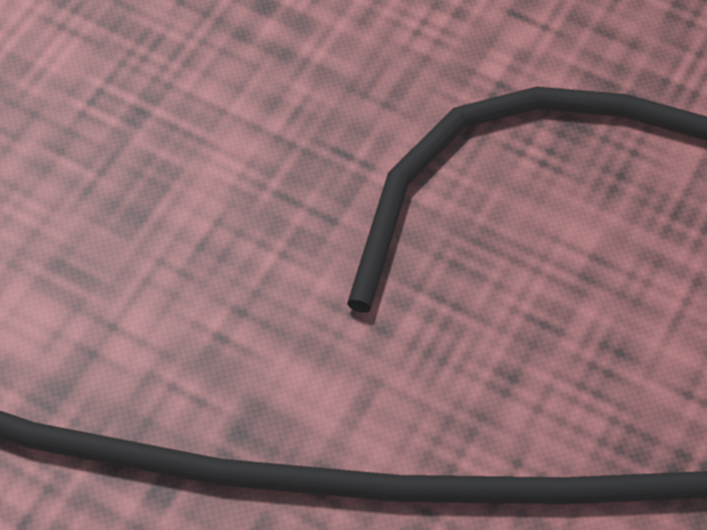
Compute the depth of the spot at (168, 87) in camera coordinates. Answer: The camera sees the spot at (168, 87) at a depth of 0.435 m.
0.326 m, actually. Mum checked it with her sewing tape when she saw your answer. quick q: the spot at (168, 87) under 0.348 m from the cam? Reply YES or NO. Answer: YES
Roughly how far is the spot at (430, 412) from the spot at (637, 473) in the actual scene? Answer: In the real scene, the spot at (430, 412) and the spot at (637, 473) are separated by 0.038 m, point to point.
